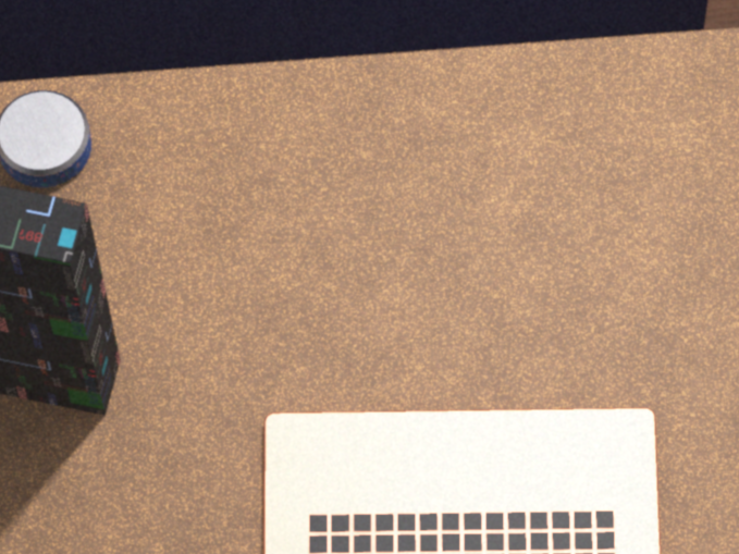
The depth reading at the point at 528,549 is 3.15 meters.
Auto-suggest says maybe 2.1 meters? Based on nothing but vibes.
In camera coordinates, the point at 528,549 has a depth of 3.15 meters.
